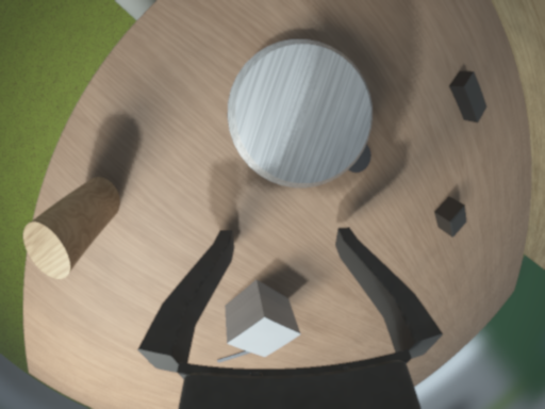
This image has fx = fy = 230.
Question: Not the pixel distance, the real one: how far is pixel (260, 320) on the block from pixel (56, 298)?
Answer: Approximately 23.8 centimetres.

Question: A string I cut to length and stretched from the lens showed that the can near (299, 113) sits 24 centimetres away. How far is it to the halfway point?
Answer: 12 centimetres.

